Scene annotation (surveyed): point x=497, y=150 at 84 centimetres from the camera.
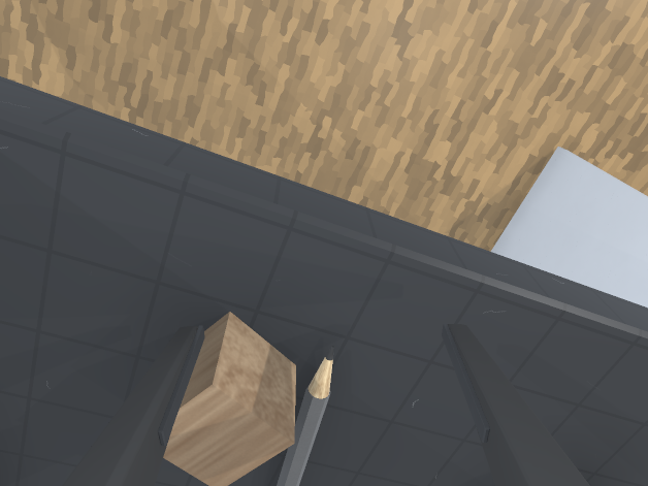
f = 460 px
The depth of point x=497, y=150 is 84 centimetres.
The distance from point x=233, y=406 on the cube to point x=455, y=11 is 75.7 centimetres.
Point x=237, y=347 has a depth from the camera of 16.8 centimetres.
